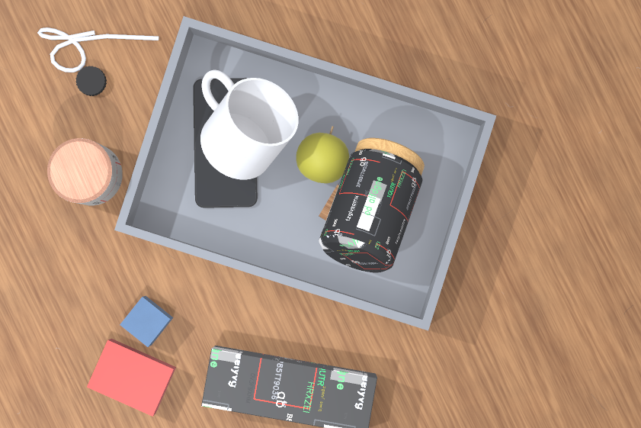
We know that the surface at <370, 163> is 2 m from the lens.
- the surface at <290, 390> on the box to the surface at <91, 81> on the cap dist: 0.43 m.
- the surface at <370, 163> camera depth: 2 m.
